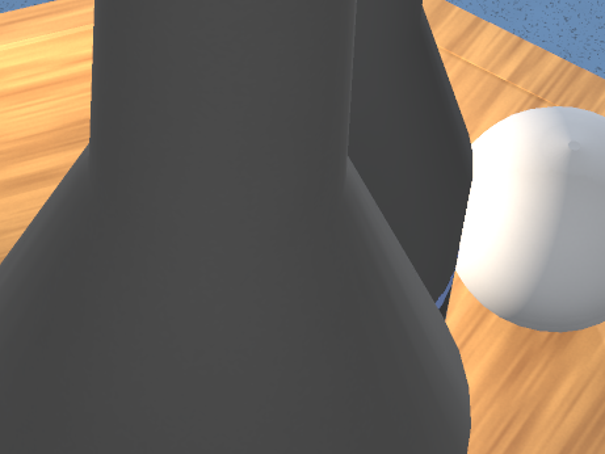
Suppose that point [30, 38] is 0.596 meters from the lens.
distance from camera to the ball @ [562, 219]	0.502 meters
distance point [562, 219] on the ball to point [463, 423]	0.209 meters
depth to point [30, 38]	0.596 meters
